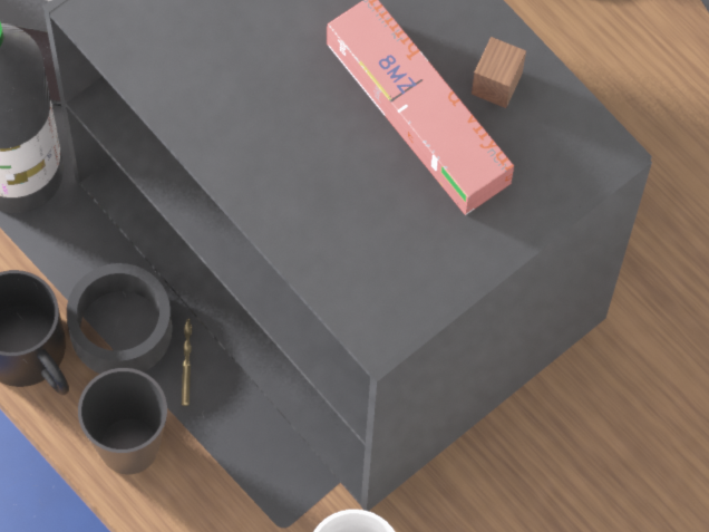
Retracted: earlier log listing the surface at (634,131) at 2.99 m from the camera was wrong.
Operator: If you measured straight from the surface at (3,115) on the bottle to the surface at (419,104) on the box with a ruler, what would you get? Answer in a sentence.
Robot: From the surface at (3,115) on the bottle to the surface at (419,104) on the box it is 0.41 m.
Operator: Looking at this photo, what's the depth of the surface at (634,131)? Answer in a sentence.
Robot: The surface at (634,131) is at a depth of 2.79 m.
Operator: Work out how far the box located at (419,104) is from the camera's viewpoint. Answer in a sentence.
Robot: The depth of the box located at (419,104) is 2.34 m.
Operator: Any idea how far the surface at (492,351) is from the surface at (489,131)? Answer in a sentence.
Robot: A straight line from the surface at (492,351) to the surface at (489,131) would be 0.22 m long.
